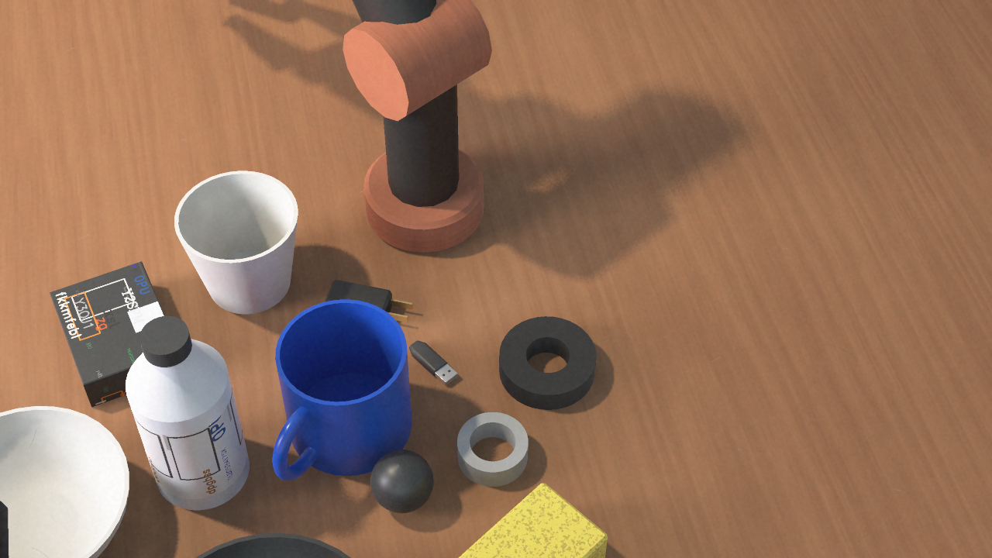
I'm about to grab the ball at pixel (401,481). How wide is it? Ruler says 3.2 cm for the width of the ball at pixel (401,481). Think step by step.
True span ~ 3.2 cm (from the question)
Answer: 3.2 cm
